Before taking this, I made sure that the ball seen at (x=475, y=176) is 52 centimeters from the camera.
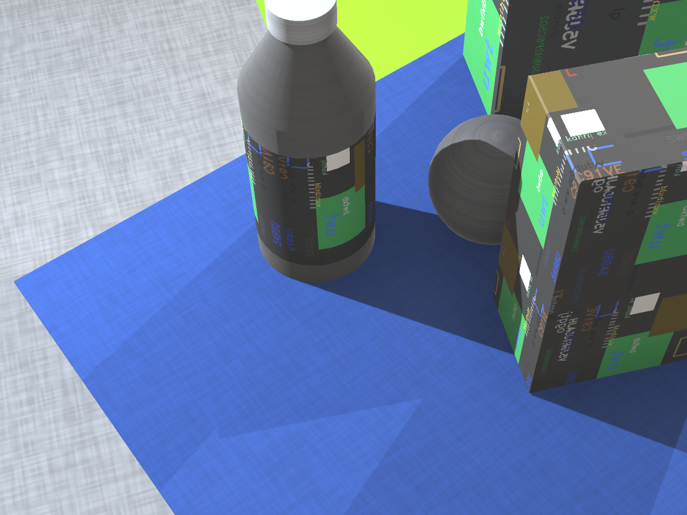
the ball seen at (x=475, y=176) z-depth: 52 centimeters
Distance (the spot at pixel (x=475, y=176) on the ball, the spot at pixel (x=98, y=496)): 81.4 centimeters
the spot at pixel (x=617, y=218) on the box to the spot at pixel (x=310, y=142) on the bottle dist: 13.8 centimeters
